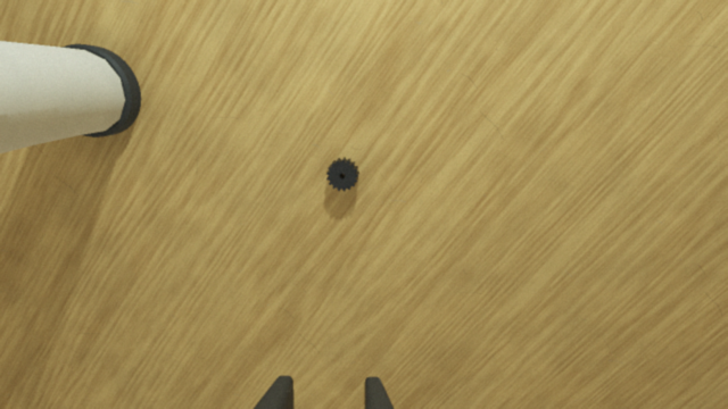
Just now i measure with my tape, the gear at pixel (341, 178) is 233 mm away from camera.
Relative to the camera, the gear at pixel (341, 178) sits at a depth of 233 mm.
